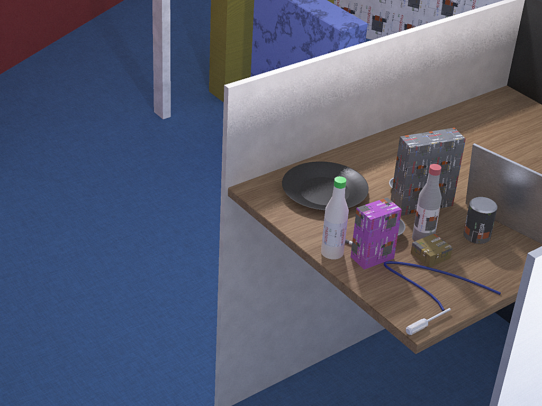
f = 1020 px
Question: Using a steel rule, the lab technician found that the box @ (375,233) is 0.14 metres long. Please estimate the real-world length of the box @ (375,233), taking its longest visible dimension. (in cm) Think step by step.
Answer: True span = 14.0 cm (your figure)
No estimate is needed, so the answer is 14.0 cm.
